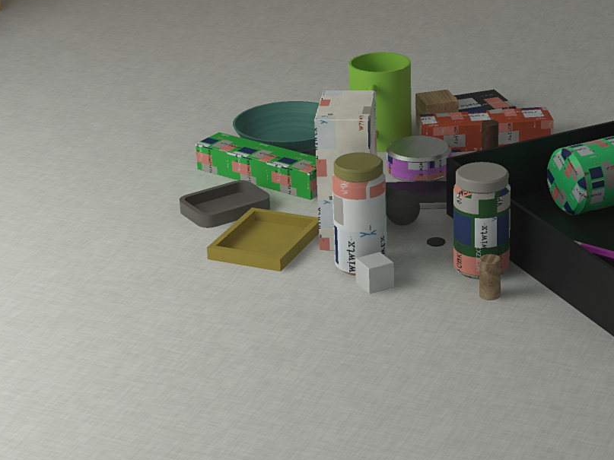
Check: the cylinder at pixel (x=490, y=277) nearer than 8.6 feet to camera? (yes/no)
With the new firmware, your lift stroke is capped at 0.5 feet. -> yes
